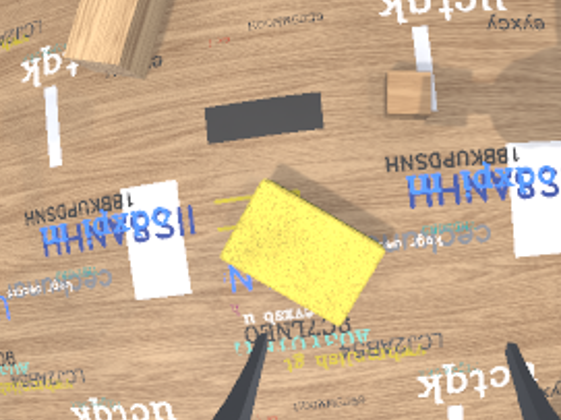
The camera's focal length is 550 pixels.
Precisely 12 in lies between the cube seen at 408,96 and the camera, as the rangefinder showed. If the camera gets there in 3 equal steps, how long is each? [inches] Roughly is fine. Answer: 4 in
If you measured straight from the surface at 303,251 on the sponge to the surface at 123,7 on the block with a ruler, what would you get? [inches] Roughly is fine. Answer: 7 in
